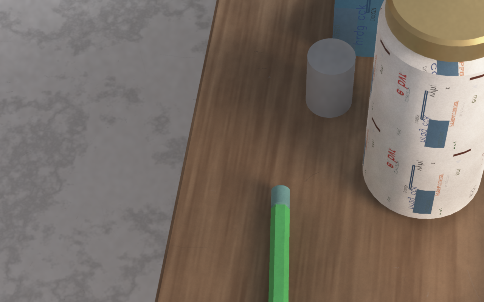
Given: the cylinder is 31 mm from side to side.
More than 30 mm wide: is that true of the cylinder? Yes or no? yes
